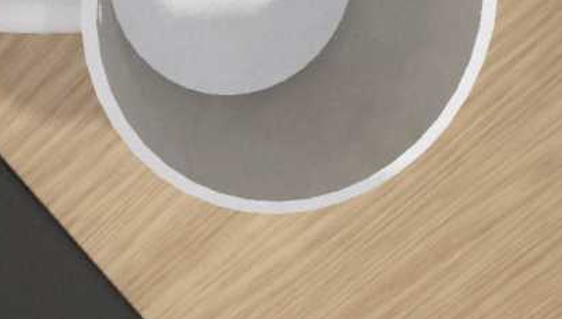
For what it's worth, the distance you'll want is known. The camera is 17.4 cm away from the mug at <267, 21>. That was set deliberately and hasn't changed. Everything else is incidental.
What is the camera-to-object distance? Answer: 17.4 cm
